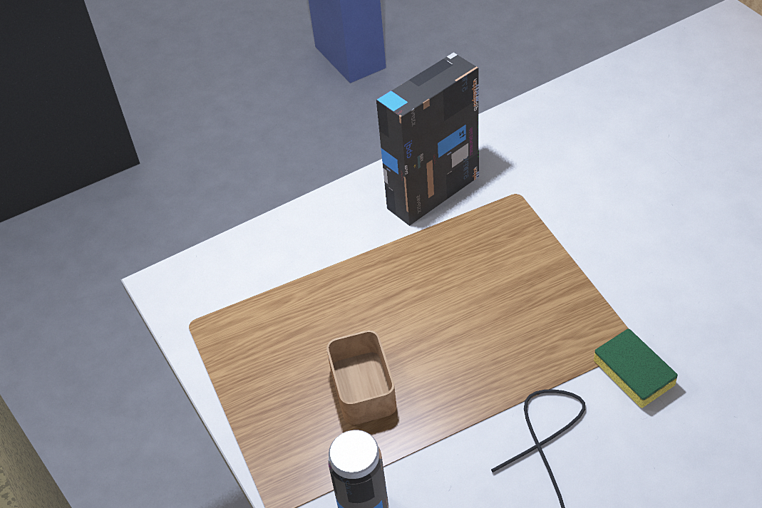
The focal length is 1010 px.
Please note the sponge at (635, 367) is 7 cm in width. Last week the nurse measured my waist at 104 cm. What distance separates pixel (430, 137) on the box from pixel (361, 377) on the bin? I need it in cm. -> It comes to 37 cm.
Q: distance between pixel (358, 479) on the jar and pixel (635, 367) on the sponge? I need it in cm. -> 43 cm
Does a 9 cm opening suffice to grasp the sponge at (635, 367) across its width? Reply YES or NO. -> YES
